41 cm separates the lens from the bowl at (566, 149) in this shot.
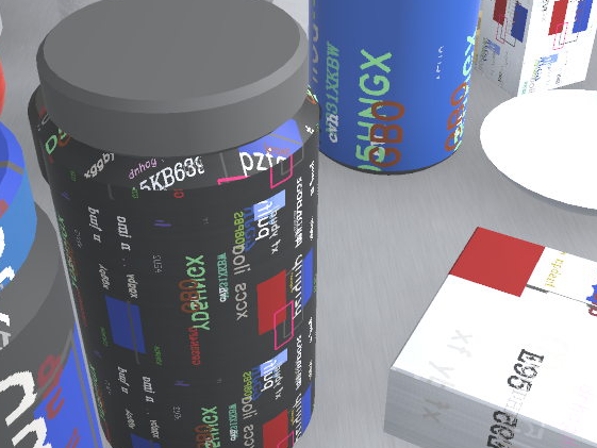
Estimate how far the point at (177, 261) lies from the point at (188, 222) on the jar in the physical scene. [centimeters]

approximately 1.2 cm

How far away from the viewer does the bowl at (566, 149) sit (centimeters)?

41 cm

